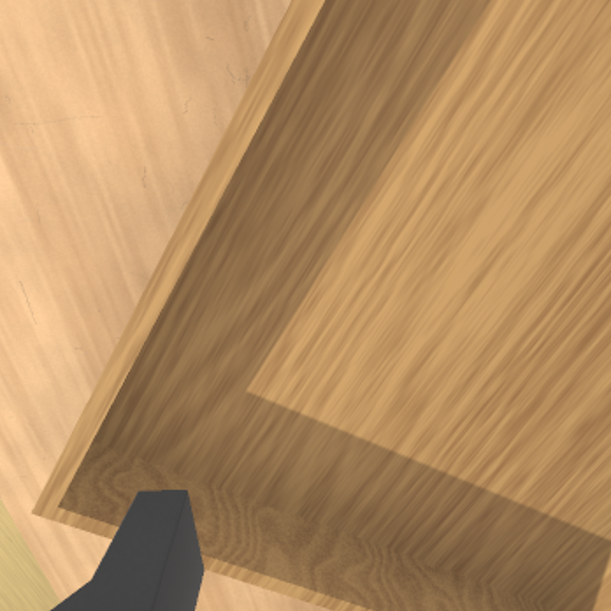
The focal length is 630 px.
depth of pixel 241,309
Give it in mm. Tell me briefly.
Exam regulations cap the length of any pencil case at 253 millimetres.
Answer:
The z-distance from the camera to pixel 241,309 is 229 millimetres.
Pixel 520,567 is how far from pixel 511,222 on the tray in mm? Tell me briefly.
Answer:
Between pixel 511,222 on the tray and pixel 520,567, the distance is 177 millimetres.
